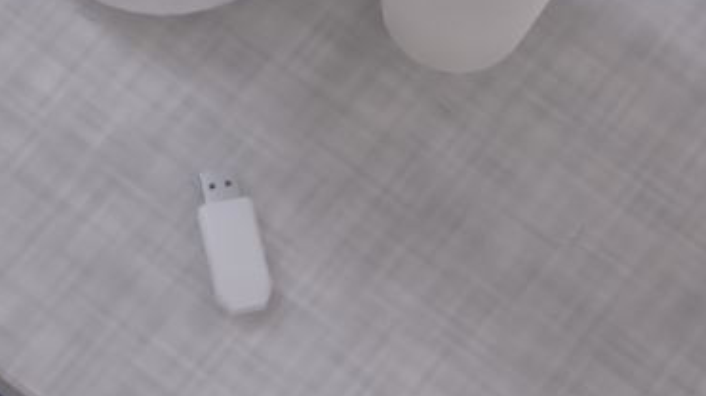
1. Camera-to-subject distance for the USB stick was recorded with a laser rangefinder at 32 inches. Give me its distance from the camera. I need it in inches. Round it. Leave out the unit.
32
